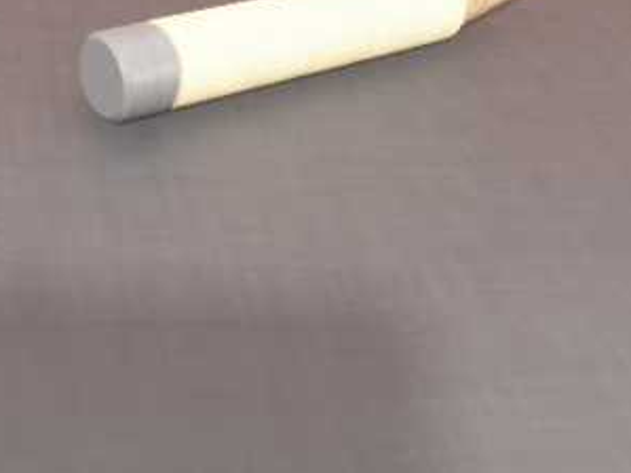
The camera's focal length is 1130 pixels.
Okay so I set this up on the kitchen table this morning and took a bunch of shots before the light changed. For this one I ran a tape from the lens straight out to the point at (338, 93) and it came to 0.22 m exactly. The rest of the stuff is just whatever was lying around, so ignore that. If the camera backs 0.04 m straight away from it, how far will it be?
0.26 m
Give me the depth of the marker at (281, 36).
0.207 m
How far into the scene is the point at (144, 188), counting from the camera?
0.182 m
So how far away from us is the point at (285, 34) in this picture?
0.207 m
